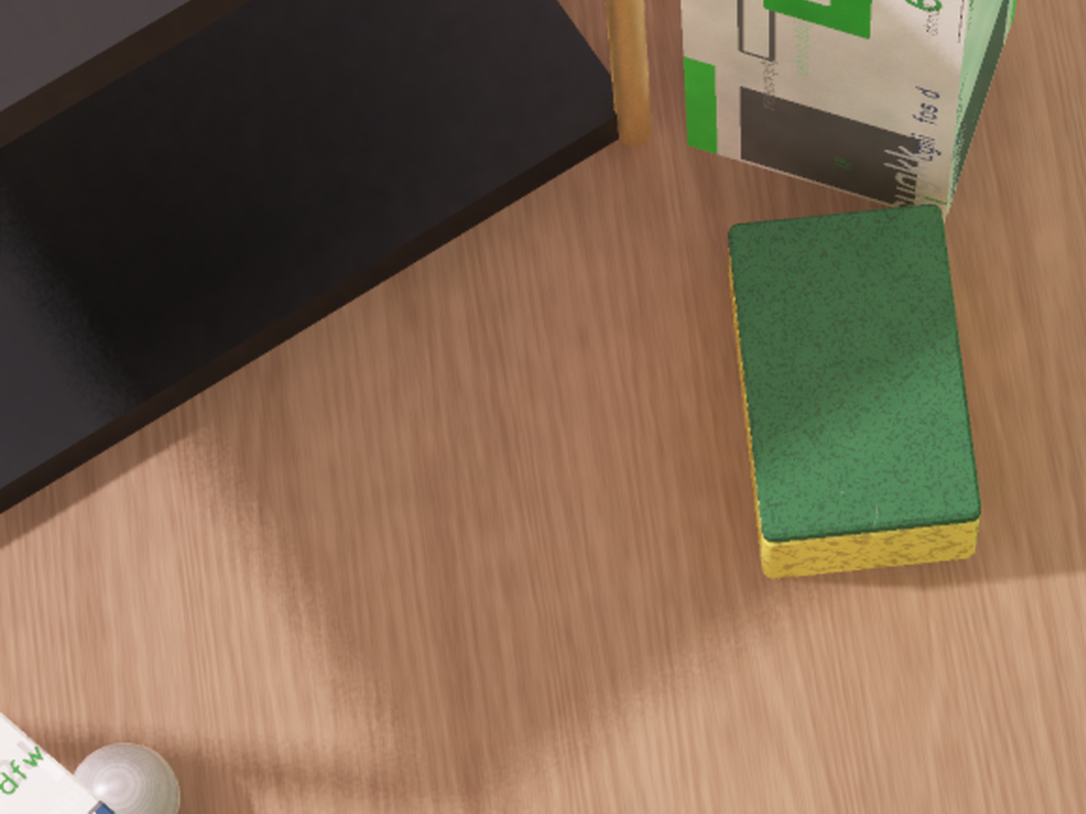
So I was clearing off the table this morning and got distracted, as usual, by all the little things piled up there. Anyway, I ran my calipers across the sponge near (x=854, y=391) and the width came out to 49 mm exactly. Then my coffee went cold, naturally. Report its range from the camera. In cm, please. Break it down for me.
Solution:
True size = 4.9 cm, as given
Edge pixels: (743, 403), (963, 378)
Size in the image = sqrt((963 - 743)**2 + (403 - 378)**2) = 221 px
Focal length ~ 4210 px
Depth = focal length * true size / size in the image = 4210 * 4.9 / 221 = 93.3 cm
